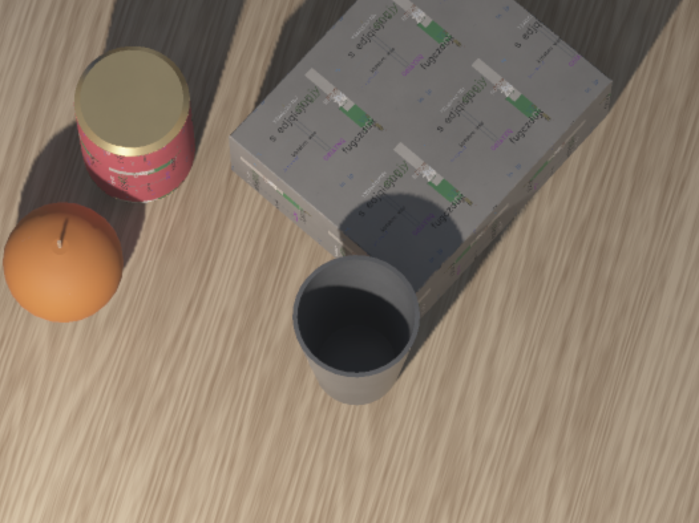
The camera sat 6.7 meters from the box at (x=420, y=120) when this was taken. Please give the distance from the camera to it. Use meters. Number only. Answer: 6.7
